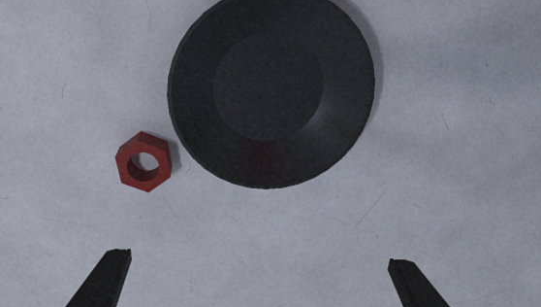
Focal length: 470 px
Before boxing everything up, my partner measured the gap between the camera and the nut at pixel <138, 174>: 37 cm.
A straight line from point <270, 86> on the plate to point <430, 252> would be 22 cm long.
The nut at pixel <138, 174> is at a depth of 37 cm.
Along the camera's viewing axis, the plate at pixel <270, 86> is 36.1 cm out.
